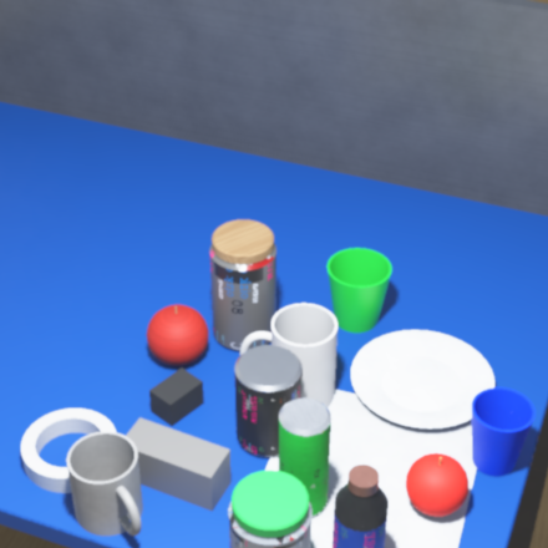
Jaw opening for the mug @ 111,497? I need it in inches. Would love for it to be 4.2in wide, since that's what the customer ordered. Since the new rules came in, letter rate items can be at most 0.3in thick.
2.8in.
